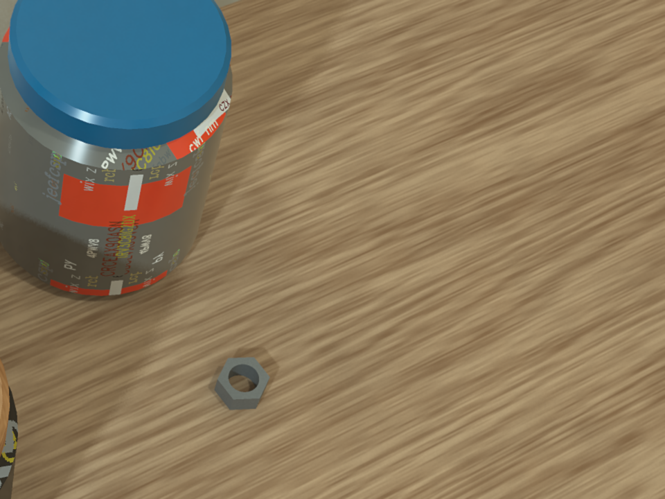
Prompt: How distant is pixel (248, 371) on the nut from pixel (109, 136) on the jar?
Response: I'd say 11.5 cm.

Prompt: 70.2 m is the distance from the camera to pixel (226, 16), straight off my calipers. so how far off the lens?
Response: About 70.2 cm, going by the photo. Is 70.2 m a typo?

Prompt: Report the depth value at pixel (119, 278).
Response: About 61 cm.

